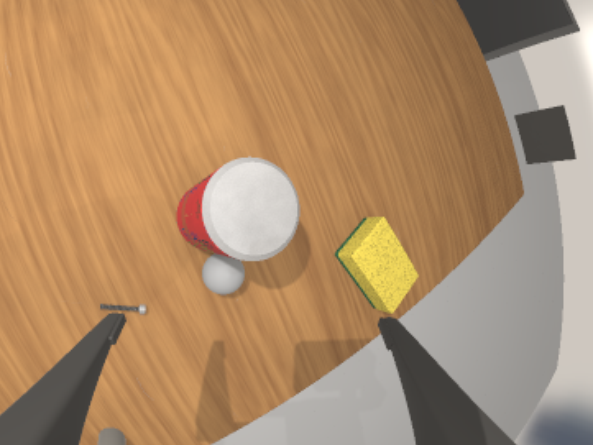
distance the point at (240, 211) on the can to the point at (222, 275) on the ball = 10 centimetres
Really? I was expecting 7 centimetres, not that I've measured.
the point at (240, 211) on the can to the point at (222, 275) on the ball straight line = 10 centimetres
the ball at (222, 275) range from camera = 27 centimetres
